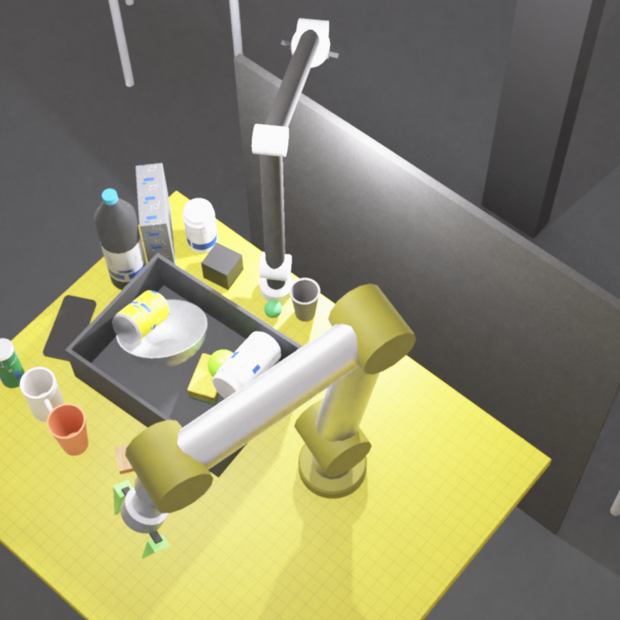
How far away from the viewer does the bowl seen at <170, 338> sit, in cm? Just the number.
278
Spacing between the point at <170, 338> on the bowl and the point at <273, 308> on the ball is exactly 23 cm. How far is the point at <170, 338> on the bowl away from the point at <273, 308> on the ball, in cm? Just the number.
23
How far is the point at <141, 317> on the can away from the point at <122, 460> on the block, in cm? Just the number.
30
